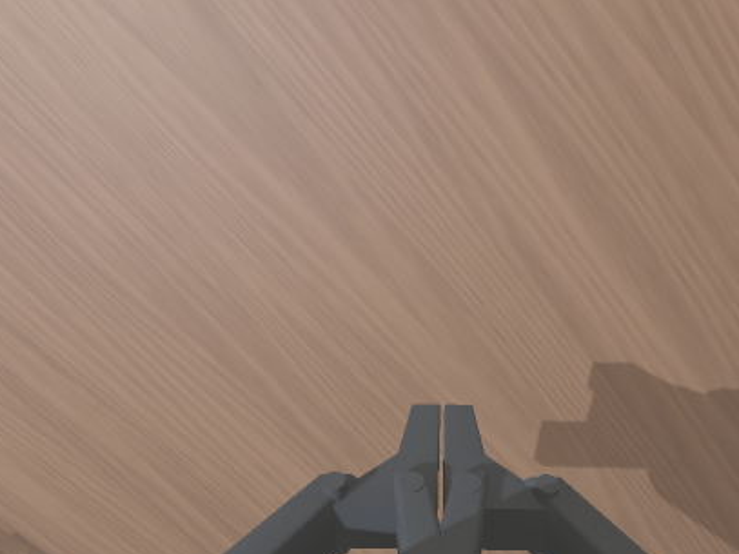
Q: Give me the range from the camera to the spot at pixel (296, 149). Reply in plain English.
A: The spot at pixel (296, 149) has a depth from the camera of 201 mm.
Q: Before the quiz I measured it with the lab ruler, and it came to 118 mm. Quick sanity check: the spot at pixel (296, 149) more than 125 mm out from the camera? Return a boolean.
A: false
